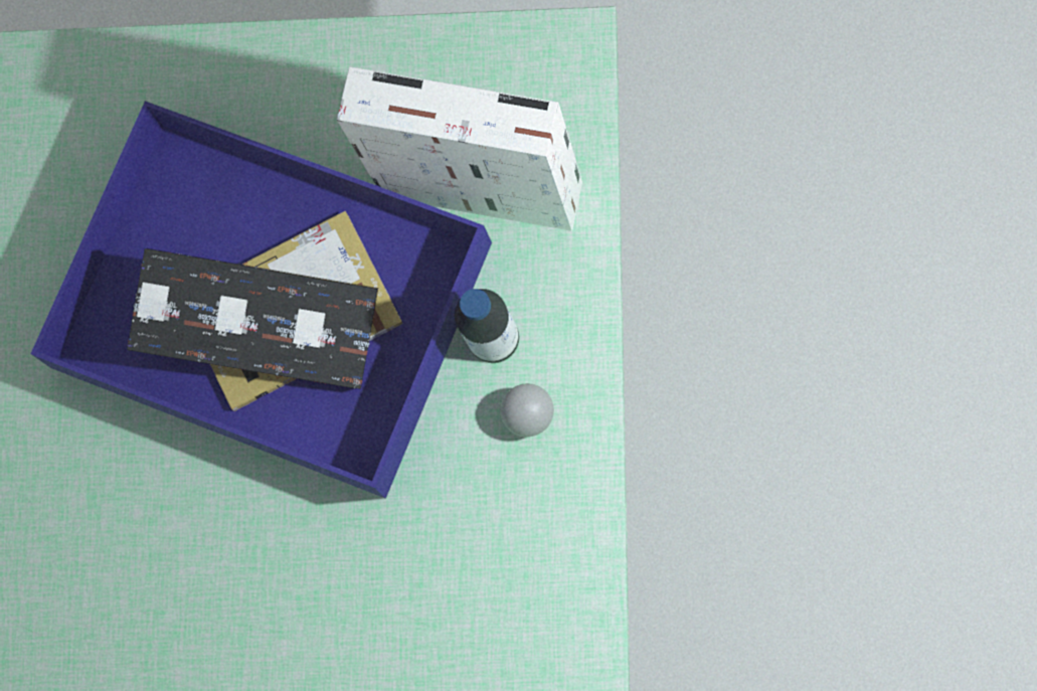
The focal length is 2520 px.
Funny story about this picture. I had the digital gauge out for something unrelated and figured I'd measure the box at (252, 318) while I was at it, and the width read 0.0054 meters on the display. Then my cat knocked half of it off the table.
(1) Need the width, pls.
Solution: Roughly 0.11 meters. The 0.0054 meters figure must have the wrong number or unit.
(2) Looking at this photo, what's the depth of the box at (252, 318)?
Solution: Around 2.67 meters.
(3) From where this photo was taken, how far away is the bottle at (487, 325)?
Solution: Around 2.58 meters.
